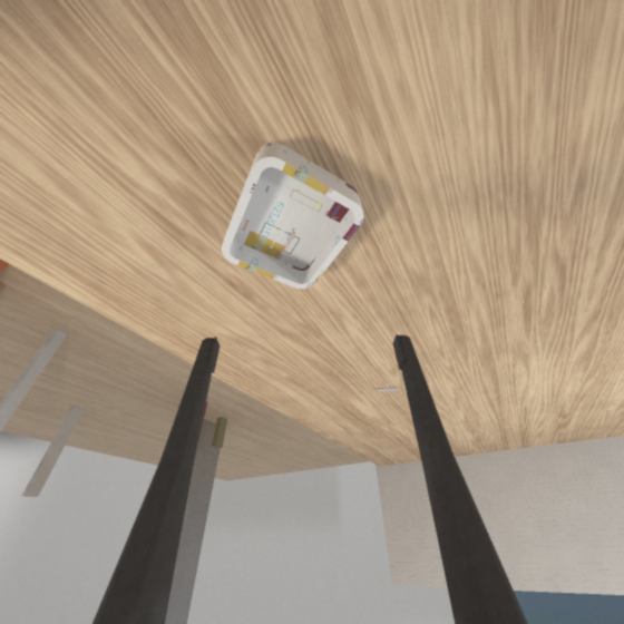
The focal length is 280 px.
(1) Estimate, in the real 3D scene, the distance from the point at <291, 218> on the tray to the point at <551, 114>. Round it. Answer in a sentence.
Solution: The point at <291, 218> on the tray and the point at <551, 114> are 0.18 m apart.
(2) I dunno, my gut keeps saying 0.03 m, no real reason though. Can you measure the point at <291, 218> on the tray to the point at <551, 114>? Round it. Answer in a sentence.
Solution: The vector from the point at <291, 218> on the tray to the point at <551, 114> has a length of 0.18 m.
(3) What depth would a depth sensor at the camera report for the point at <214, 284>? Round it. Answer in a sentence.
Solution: The camera is separated from the point at <214, 284> by 0.28 m.
